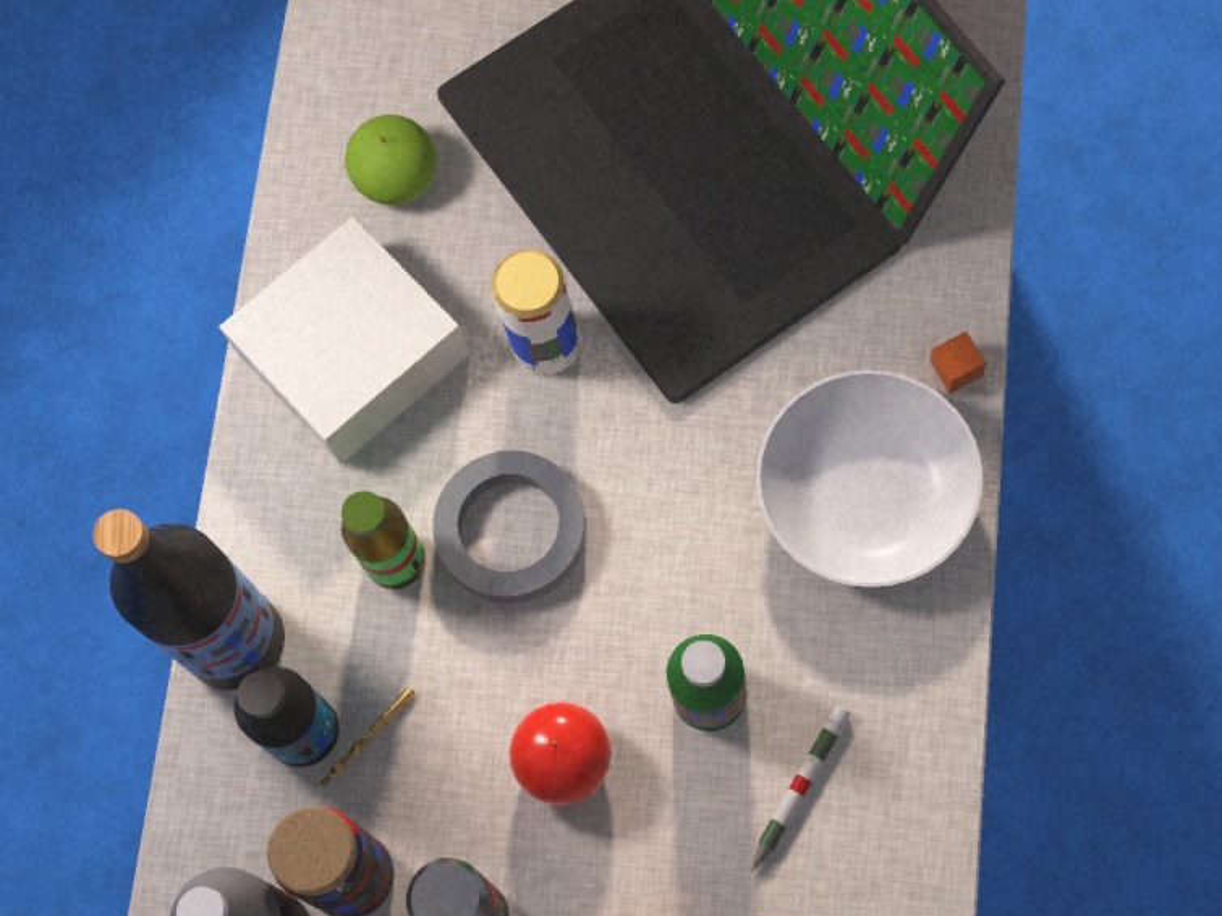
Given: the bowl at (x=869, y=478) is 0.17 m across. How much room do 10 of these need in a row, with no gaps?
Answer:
It works out to 1.7 m.
